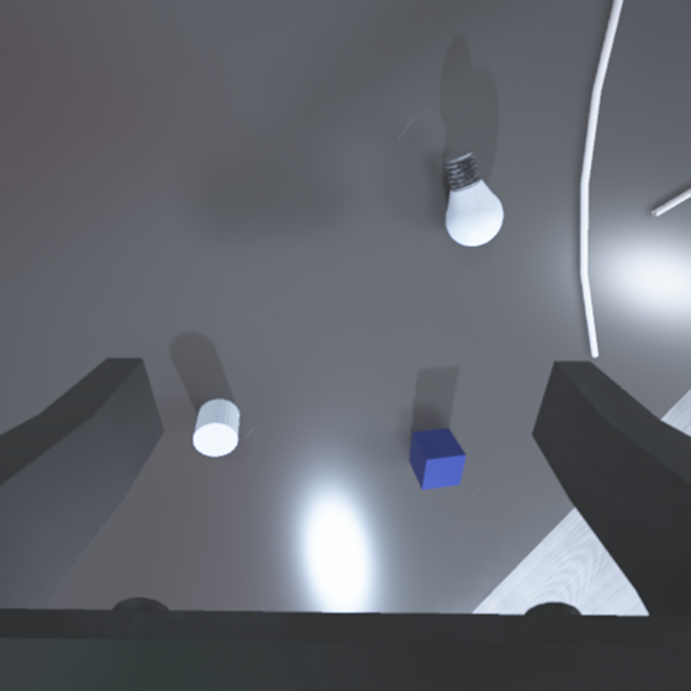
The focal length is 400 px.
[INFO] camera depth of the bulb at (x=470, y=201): 18 cm
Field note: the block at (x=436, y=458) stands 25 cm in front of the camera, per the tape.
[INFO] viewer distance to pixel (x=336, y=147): 18 cm
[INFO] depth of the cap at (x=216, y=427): 21 cm
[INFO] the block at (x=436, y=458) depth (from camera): 25 cm
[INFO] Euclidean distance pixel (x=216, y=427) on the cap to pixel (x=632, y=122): 27 cm
